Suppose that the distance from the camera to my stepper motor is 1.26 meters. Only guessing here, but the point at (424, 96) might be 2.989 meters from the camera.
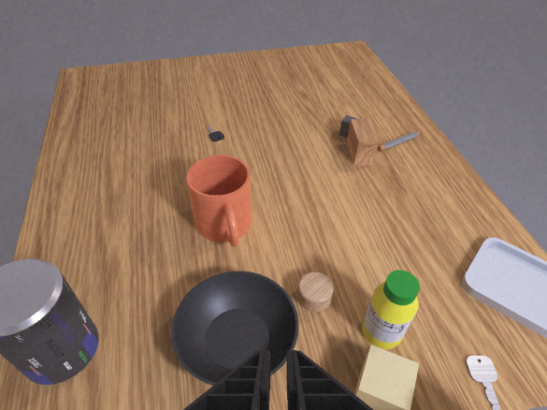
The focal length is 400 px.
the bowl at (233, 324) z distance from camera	0.43 meters
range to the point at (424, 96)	2.52 meters
